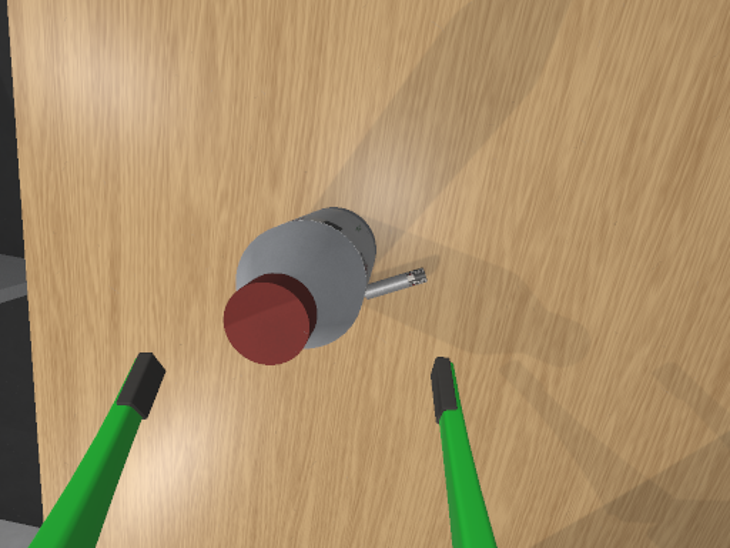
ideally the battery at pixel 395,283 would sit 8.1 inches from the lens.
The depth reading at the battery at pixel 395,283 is 10.2 inches.
